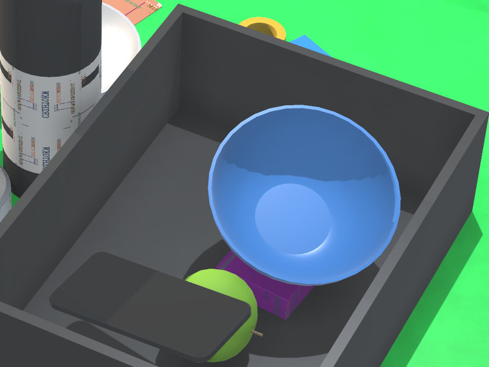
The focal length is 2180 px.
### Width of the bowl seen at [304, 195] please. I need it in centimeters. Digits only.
16

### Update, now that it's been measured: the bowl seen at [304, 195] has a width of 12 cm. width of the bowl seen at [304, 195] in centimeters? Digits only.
12

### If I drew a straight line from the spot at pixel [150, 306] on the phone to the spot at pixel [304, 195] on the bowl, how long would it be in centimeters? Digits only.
16

